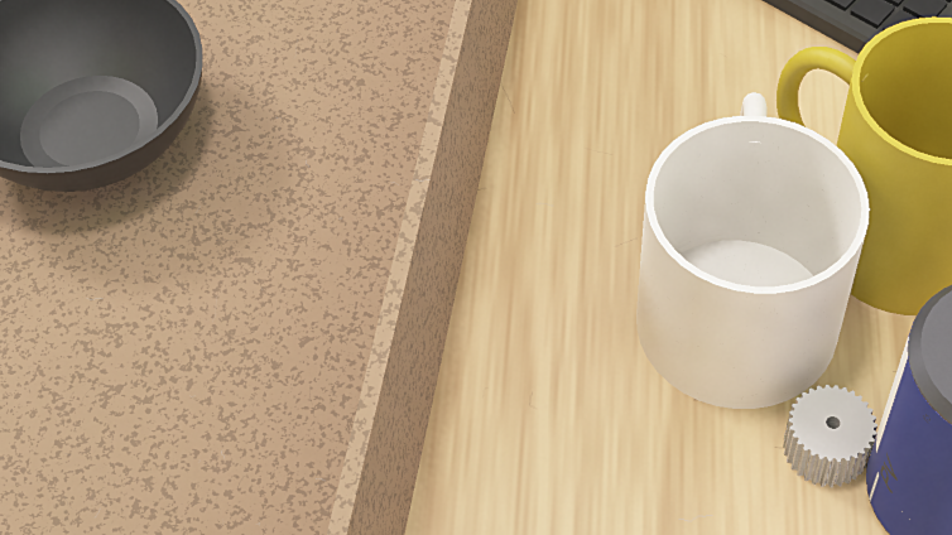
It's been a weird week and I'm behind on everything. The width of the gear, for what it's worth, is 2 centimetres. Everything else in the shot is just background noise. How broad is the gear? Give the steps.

True size ≈ 2.0 cm, as given
There's nothing to calculate: the width is 2.0 cm.
